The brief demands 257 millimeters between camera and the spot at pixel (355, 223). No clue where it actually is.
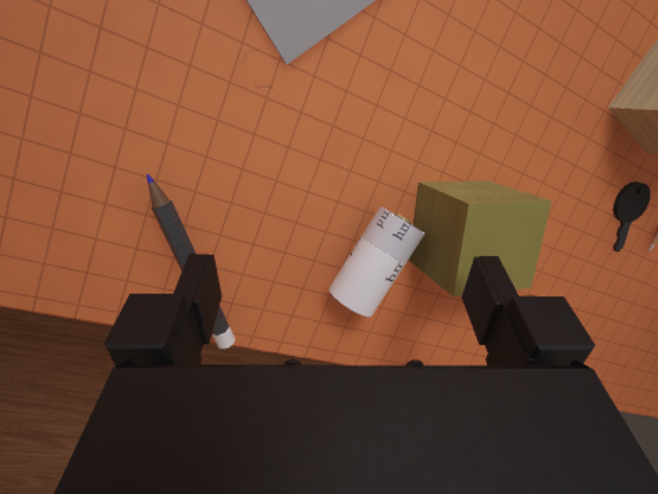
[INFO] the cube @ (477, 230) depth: 180 millimeters.
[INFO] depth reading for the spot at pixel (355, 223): 211 millimeters.
